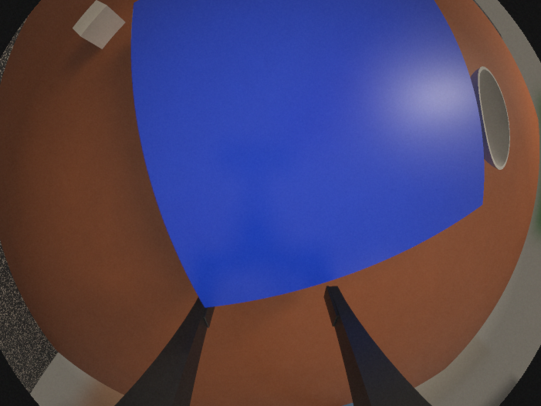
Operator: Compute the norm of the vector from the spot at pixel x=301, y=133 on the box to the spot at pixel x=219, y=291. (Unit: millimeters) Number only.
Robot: 79
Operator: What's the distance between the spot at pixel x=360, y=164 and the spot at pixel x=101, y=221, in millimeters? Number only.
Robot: 169
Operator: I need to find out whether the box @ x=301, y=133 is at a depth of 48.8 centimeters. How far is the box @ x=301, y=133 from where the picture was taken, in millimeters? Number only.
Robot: 69
